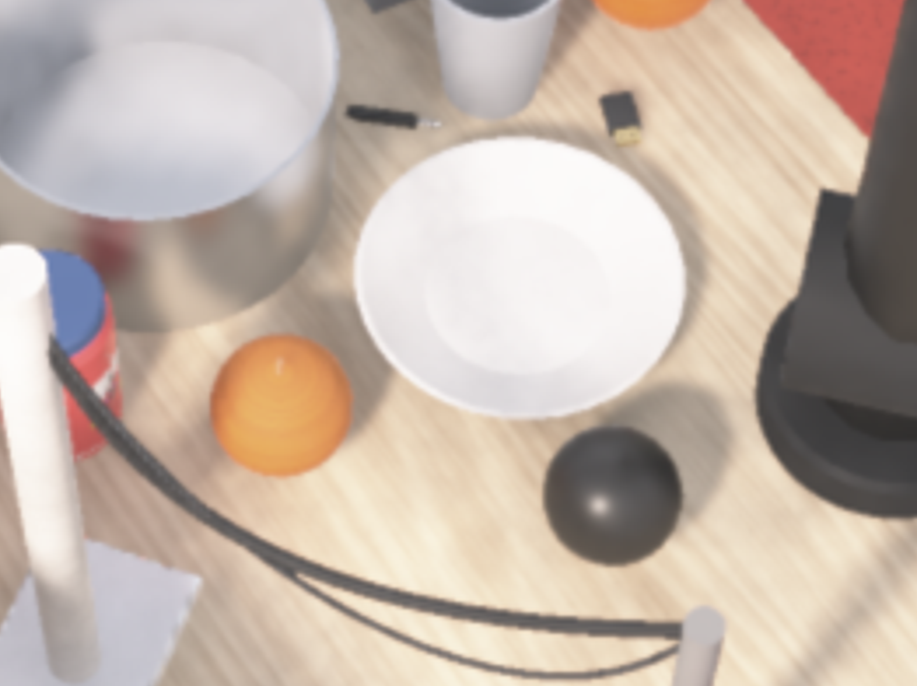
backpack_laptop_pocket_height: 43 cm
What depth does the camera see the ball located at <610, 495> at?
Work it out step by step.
Physical size ≈ 6.7 cm
Edge pixels: (544, 495), (680, 495)
Size in pixels = 680 − 544 = 136 px
Focal length ≈ 3030 px
Distance = focal length × physical size / size in pixels = 3030 × 6.7 / 136 = 149.3 cm
